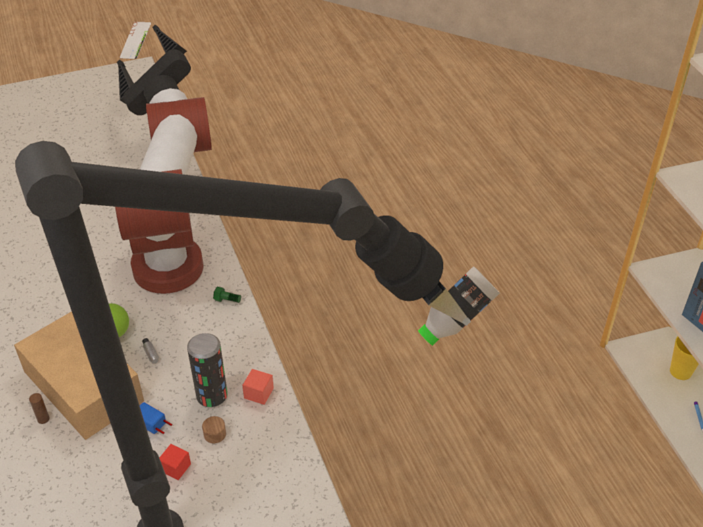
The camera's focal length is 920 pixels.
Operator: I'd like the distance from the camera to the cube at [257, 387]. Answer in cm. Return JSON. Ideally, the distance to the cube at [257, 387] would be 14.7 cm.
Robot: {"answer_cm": 151.8}
